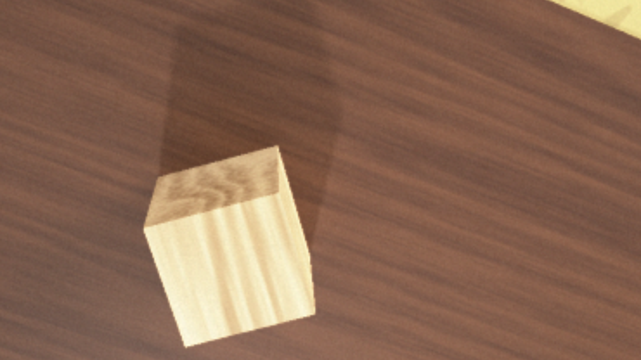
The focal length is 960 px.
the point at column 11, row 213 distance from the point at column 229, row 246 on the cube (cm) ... 7.2
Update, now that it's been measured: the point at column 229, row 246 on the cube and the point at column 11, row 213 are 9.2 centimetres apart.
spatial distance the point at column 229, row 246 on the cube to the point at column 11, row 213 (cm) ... 9.2
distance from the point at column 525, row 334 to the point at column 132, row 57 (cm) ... 18.1
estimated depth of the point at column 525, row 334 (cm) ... 37.4
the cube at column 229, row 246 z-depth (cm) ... 30.5
